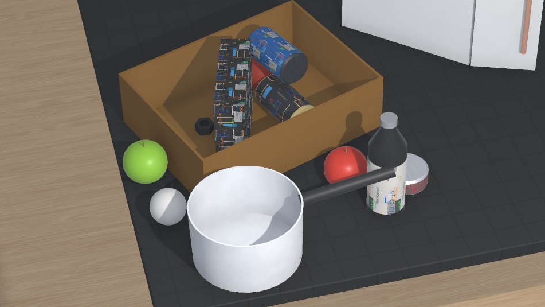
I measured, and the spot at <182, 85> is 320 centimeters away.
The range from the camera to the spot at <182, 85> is 320 centimeters.
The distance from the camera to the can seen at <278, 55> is 306 centimeters.
